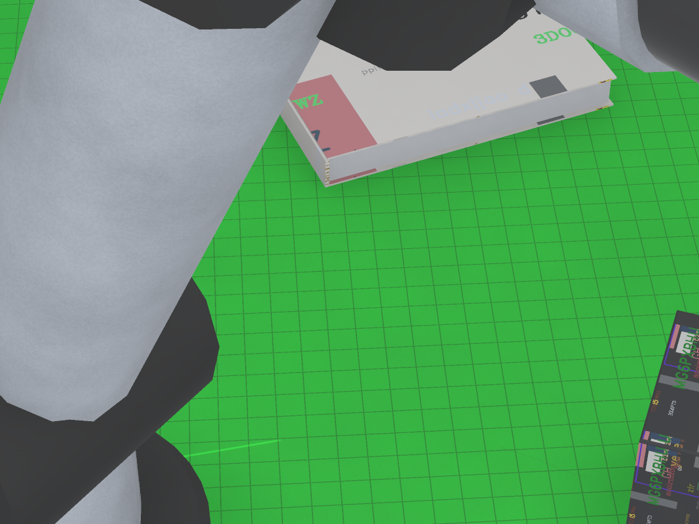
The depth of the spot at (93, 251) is 51.1 cm.
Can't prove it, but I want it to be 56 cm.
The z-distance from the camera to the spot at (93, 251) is 51.1 cm.
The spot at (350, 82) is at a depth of 88.9 cm.
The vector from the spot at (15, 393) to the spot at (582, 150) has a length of 37.1 cm.
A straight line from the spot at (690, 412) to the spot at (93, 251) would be 24.6 cm long.
